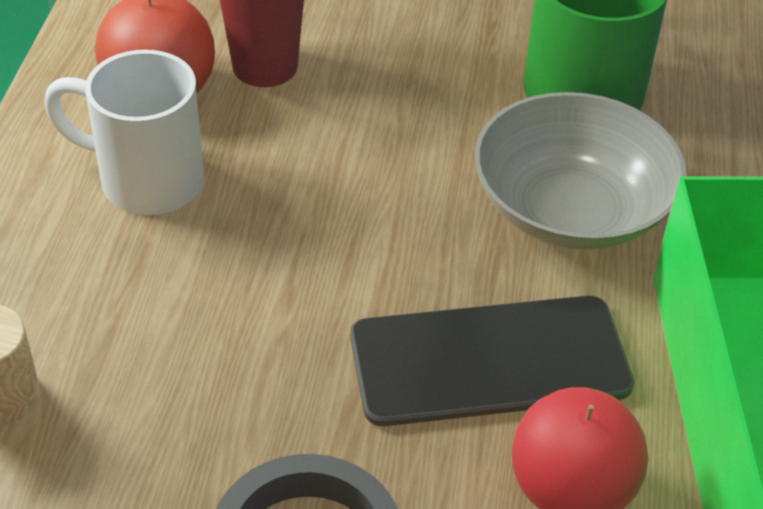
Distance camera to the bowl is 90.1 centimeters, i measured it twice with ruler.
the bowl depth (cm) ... 90.1
